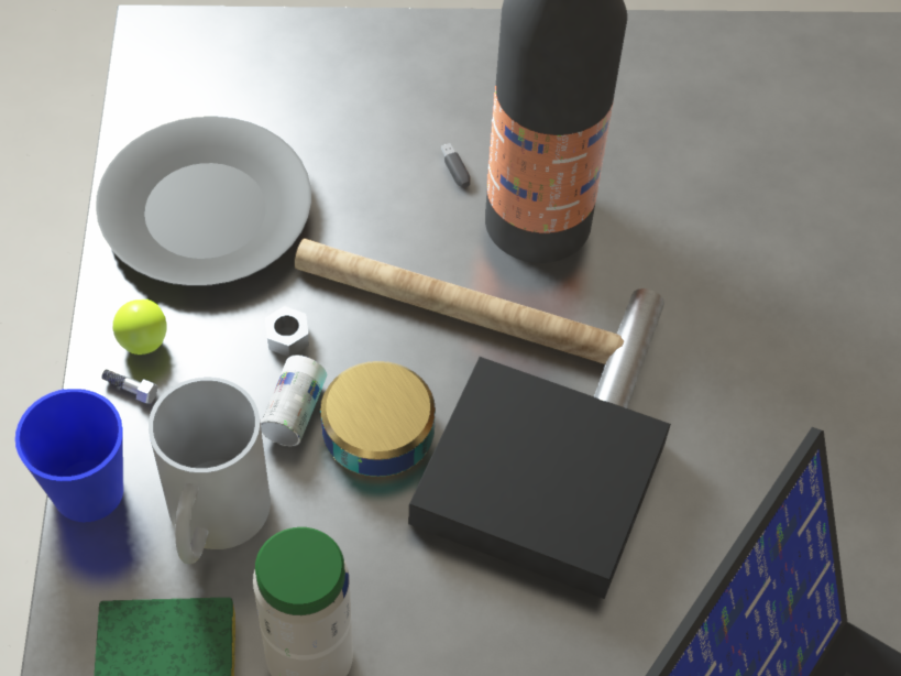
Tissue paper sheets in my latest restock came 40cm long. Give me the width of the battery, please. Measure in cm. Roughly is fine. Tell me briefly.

Measured across, the battery comes to 3cm.

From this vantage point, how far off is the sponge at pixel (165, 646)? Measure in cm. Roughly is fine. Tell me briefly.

The distance between the lens and the sponge at pixel (165, 646) is 109cm.

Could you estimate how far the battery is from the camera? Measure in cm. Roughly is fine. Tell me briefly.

The distance between the lens and the battery is 119cm.

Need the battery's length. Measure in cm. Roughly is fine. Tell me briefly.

The true length of the battery, not its pixel size, is 7cm.

